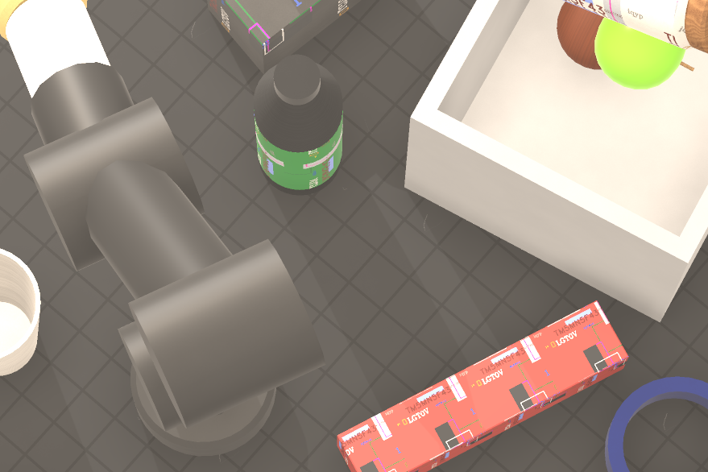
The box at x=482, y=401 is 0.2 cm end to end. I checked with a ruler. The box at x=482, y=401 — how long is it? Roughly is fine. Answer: About 0.2 m, going by the photo. Is 0.2 cm a typo?
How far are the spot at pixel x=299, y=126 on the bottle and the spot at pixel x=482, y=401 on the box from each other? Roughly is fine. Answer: 0.2 m
